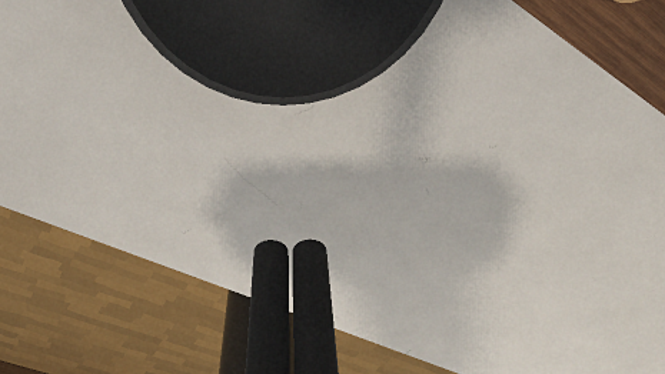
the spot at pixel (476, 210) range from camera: 9.5 inches.
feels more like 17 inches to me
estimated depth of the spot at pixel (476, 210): 9.5 inches.
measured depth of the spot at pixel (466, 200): 9.4 inches.
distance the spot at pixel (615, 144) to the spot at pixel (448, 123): 2.9 inches.
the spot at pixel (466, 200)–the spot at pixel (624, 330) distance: 5.8 inches.
